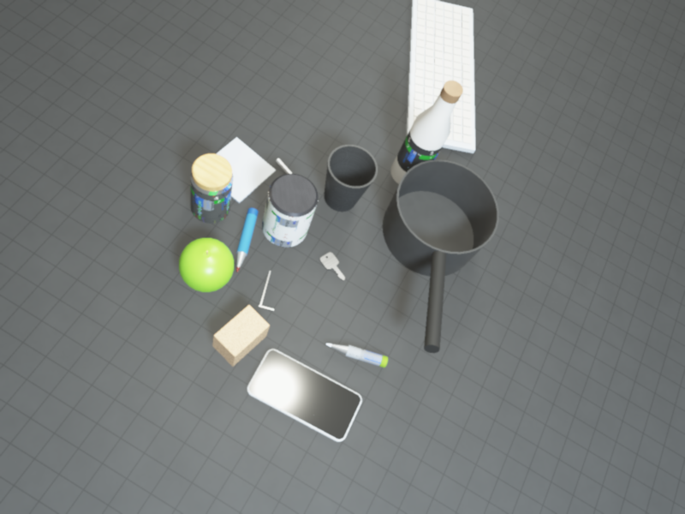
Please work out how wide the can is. Around 7 cm
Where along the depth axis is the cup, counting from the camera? Around 108.1 cm
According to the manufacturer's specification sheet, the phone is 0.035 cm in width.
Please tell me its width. That 0.035 cm doesn't fit this picture. I'd estimate 7.4 cm.
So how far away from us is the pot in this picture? Around 111.6 cm
